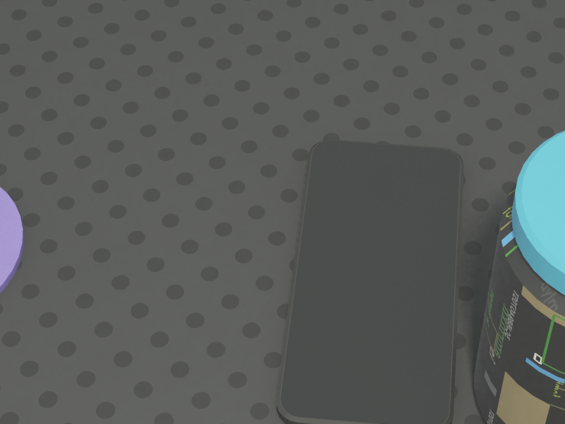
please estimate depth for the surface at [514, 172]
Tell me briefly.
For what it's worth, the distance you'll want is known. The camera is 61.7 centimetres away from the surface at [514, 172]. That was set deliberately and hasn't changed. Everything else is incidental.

The surface at [514, 172] has a depth from the camera of 61.7 centimetres.

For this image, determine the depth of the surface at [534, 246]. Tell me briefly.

The distance from the camera to the surface at [534, 246] is 43.7 centimetres.

